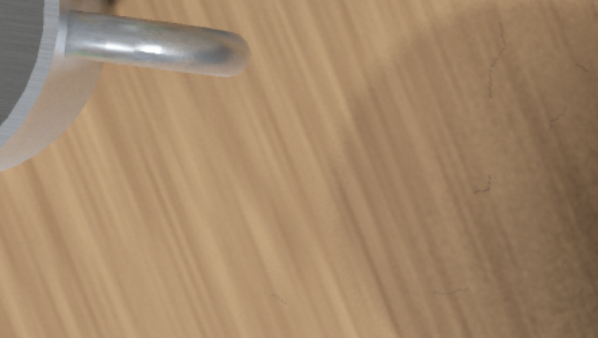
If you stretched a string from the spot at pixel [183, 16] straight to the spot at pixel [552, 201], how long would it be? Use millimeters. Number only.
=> 101
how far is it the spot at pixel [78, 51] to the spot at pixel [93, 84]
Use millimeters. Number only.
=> 89
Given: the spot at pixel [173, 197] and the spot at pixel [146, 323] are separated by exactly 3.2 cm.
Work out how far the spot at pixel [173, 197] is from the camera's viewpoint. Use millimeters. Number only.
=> 590
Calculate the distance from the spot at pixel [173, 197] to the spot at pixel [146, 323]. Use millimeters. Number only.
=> 32
